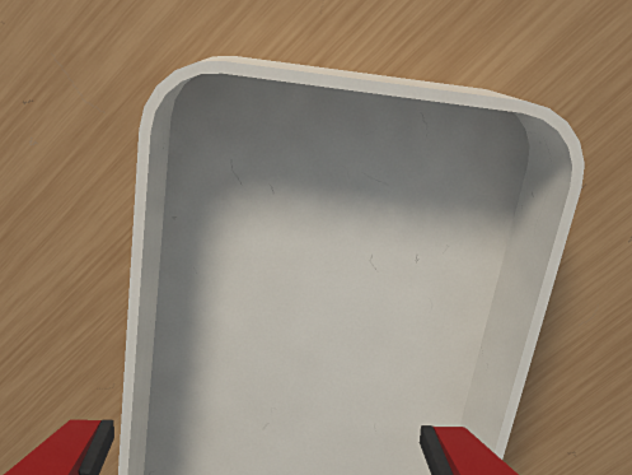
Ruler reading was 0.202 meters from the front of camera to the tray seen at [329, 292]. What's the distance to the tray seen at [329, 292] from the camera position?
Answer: 0.202 meters, going by the figure you gave.
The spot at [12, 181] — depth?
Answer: It's 0.19 meters away.
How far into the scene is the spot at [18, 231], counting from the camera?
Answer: The camera is 0.195 meters from the spot at [18, 231].
